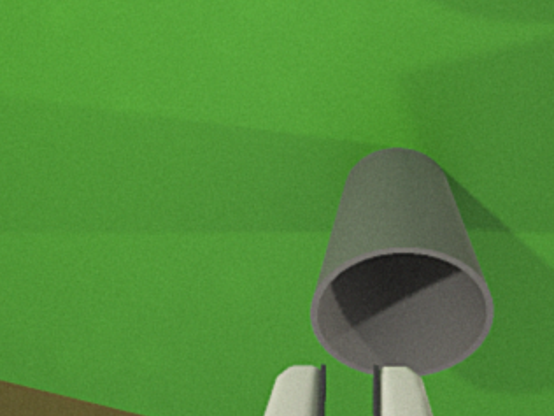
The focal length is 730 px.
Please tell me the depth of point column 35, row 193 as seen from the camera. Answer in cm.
41.4
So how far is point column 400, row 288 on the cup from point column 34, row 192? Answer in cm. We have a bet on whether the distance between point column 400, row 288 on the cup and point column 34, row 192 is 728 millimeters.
20.3
